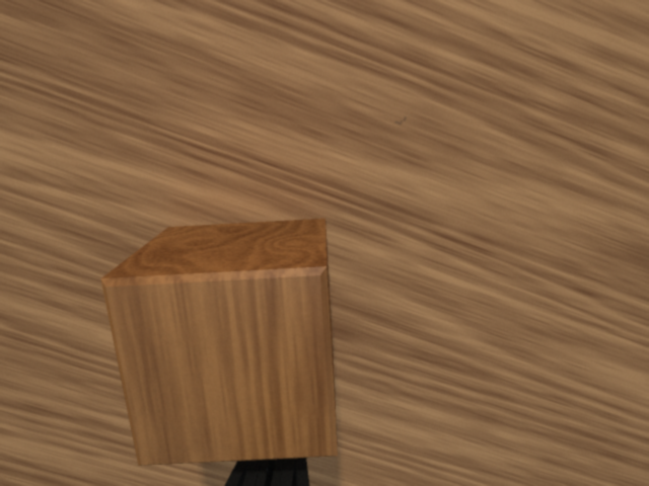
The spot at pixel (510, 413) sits 10.2 cm from the camera.
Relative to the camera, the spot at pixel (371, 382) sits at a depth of 9.9 cm.
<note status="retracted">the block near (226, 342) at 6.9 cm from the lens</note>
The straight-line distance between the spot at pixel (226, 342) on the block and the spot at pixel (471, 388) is 6 cm.
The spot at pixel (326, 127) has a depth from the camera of 8.5 cm.
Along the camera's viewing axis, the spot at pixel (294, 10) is 8 cm out.
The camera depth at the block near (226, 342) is 6.4 cm.
